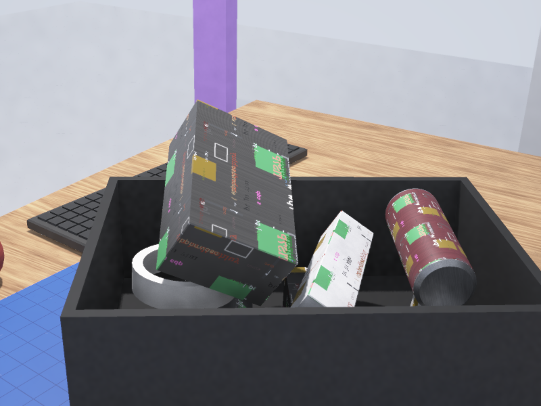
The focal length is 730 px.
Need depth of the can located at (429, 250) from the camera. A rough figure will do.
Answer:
24 in.
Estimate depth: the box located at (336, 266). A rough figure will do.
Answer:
25 in.
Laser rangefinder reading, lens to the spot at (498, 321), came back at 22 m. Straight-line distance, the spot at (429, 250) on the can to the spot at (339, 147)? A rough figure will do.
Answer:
24 in.
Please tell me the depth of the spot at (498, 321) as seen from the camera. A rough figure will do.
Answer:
About 22 in, going by the photo. Is 22 m a typo?
